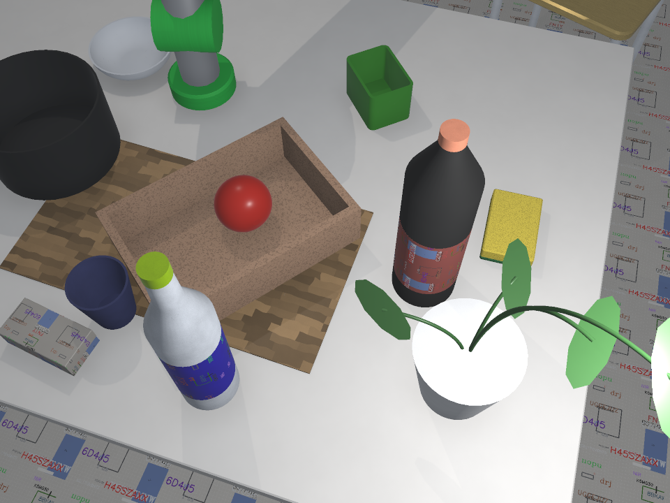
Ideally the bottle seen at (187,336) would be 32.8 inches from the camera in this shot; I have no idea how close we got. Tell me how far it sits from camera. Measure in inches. 26.3 inches or so.
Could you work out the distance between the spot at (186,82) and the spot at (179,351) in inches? Just about 21.9 inches.
